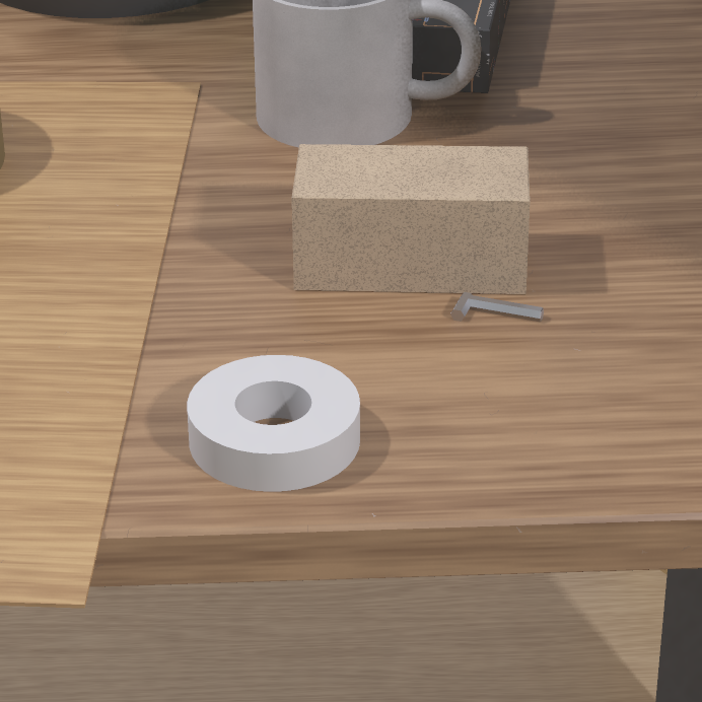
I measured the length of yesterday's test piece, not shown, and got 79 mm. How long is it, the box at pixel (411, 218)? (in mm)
106 mm end to end.
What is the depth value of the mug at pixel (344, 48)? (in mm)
1101 mm.
